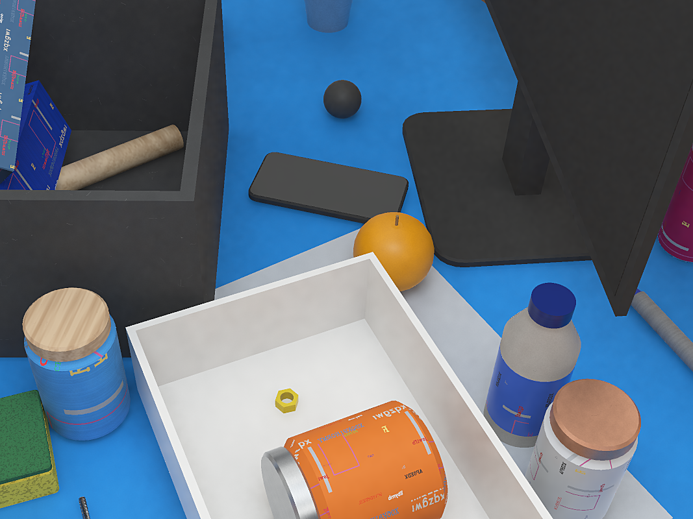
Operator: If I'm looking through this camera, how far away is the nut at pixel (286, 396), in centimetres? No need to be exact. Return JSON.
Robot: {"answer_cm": 73}
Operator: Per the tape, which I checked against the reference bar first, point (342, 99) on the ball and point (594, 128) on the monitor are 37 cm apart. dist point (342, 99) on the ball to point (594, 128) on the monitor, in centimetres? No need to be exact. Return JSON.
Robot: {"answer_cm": 37}
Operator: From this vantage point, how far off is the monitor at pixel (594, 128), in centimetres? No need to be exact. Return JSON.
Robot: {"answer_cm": 71}
